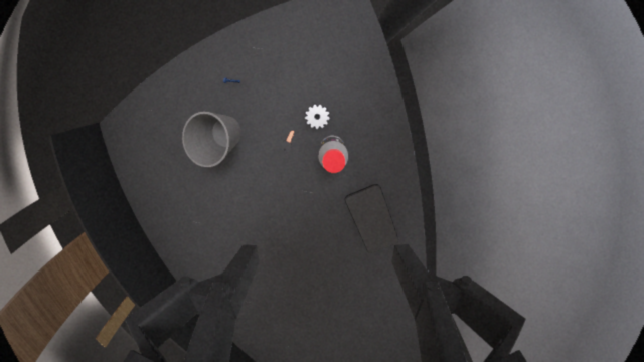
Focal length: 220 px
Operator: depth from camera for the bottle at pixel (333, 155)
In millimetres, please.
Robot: 284 millimetres
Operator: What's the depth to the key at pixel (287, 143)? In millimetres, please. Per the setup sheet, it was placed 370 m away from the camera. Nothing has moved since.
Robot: That 370 m doesn't fit this picture. I'd estimate 371 millimetres.
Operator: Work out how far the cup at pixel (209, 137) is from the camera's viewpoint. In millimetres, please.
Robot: 356 millimetres
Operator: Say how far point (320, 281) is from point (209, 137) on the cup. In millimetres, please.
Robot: 396 millimetres
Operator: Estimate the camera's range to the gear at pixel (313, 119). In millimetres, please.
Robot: 342 millimetres
